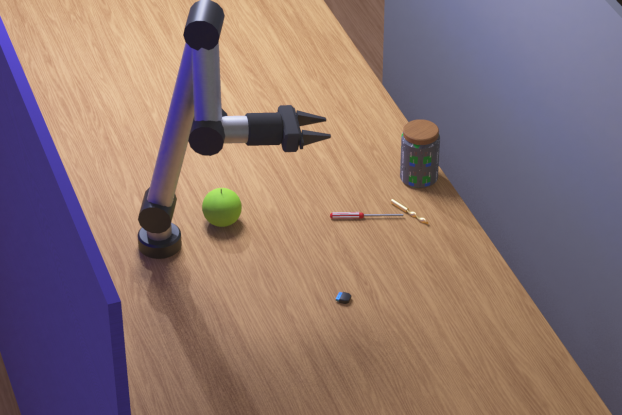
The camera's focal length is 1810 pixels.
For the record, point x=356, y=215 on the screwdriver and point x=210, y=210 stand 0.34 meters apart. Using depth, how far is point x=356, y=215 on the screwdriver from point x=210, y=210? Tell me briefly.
Using the given value, 0.34 meters.
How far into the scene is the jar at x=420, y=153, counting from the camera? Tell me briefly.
4.2 meters from the camera.
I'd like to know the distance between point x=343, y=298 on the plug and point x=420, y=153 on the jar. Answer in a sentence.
I get 0.45 meters.
